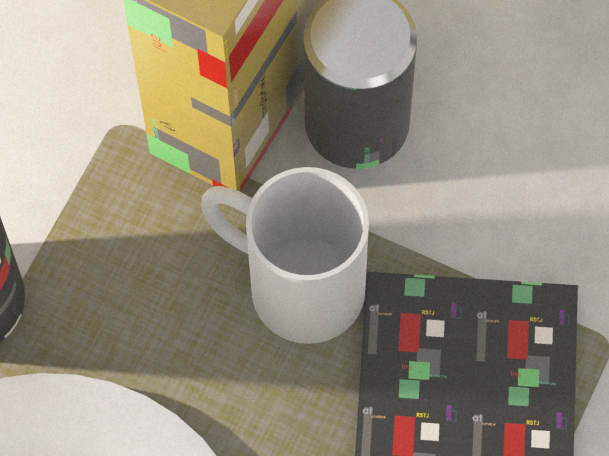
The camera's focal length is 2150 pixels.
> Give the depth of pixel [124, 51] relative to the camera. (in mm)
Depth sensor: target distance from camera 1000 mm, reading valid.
It's 1000 mm away.
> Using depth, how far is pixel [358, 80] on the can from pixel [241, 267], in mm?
It comes to 112 mm.
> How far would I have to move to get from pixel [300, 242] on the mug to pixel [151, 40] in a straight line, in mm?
It comes to 138 mm.
